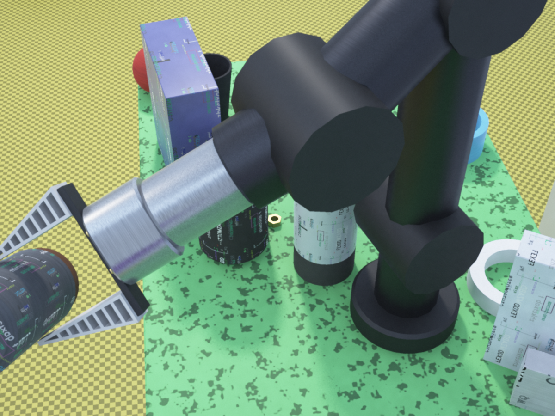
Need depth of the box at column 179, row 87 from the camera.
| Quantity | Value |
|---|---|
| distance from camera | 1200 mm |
That's 1200 mm.

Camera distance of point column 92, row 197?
It's 2765 mm away.

